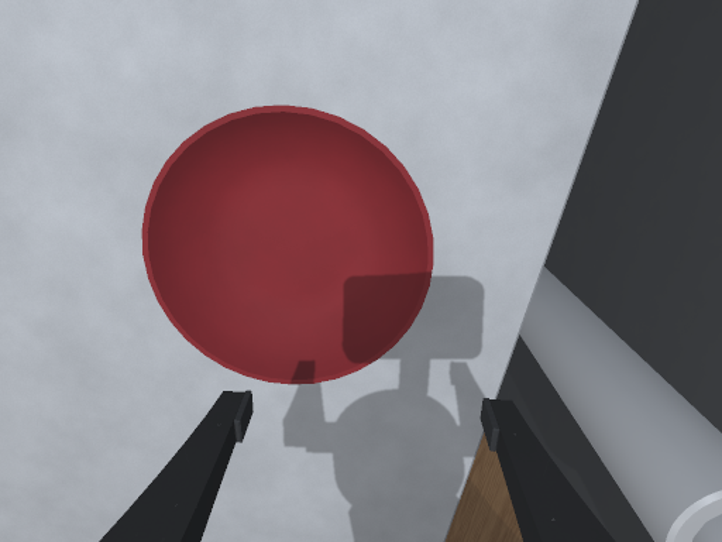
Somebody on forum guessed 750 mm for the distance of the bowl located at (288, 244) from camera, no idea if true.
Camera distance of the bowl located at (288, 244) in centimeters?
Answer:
around 27.4 cm
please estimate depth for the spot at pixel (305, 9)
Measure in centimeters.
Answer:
around 23.7 cm
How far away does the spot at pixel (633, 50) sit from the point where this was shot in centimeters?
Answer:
around 90.1 cm
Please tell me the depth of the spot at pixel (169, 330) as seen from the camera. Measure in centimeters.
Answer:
around 29.8 cm
